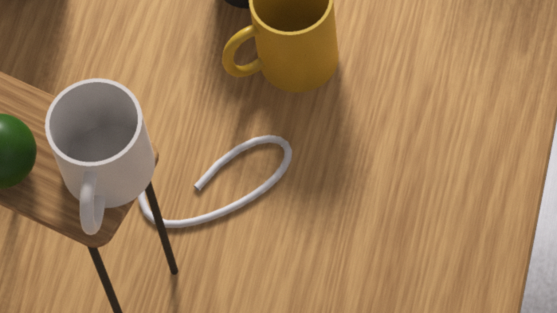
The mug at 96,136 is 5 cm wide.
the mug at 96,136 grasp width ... 5 cm.
